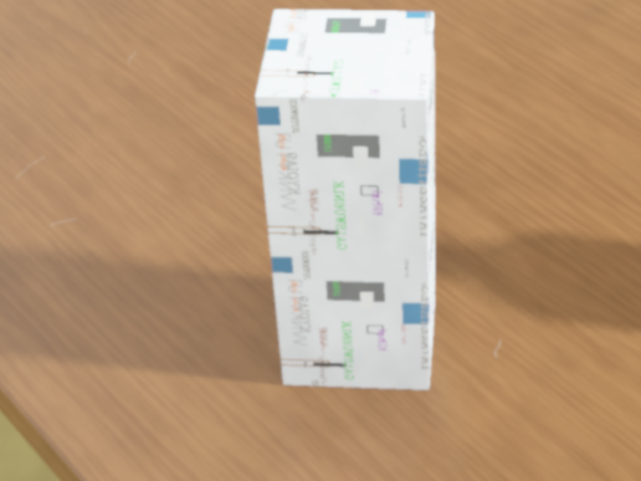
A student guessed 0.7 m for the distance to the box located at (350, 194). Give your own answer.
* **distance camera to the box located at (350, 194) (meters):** 0.739
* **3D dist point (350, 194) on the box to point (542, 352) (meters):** 0.166
